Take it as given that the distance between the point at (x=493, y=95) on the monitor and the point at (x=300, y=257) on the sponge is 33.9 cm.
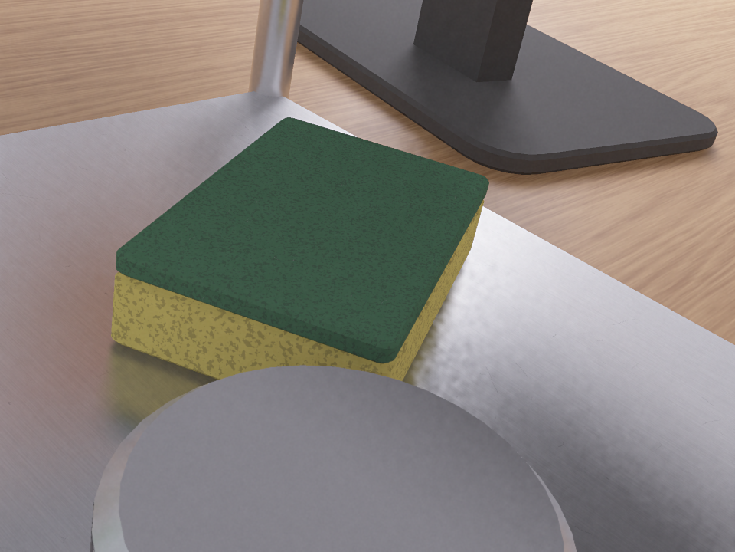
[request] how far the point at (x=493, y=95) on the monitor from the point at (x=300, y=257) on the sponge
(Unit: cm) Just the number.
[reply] 33.9
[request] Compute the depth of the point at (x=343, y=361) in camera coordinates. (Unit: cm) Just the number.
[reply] 29.5
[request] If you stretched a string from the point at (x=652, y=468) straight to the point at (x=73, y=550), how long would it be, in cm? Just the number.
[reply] 18.2
